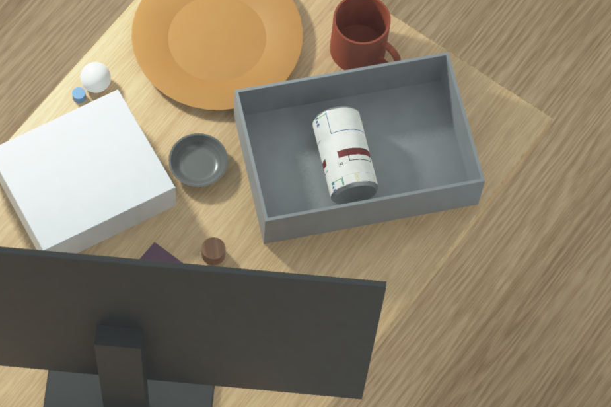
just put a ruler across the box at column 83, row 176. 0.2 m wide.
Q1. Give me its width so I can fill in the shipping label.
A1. 0.2 m

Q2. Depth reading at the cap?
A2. 2.72 m

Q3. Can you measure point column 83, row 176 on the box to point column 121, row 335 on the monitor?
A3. 0.38 m

